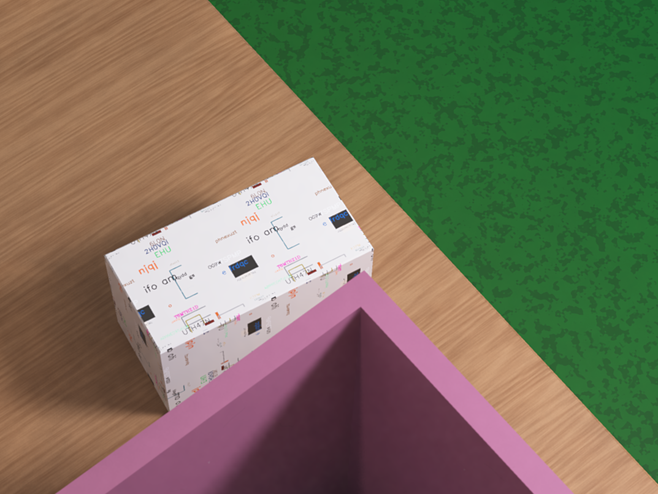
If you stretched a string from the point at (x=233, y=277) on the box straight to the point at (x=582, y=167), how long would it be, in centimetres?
Somewhere around 98.8 centimeters.
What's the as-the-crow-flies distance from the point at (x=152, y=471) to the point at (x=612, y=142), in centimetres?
~121.3 centimeters
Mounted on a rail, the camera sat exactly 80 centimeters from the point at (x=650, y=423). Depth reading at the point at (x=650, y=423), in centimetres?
The stated value is 80 centimeters.
